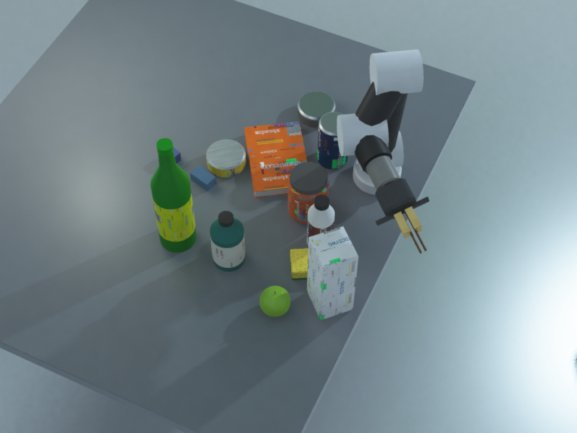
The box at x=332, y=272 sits 6.2 feet from the camera.
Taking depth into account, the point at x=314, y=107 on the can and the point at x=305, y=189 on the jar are 1 foot apart.
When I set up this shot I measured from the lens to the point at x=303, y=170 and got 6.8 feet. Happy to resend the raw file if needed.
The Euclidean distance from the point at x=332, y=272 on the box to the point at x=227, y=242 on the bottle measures 0.8 feet.
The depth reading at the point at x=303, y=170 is 6.8 feet.
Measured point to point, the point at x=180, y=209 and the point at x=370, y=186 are 1.4 feet apart.
